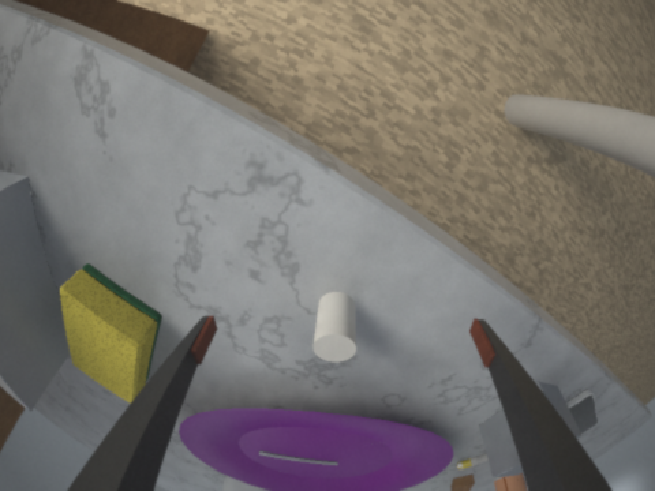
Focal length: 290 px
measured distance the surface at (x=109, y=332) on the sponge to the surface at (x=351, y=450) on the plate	0.213m
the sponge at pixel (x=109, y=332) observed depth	0.123m
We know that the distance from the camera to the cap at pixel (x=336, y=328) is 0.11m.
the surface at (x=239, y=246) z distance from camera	0.123m
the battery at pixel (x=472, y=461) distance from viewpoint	0.229m
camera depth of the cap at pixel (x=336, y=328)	0.11m
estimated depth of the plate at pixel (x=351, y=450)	0.211m
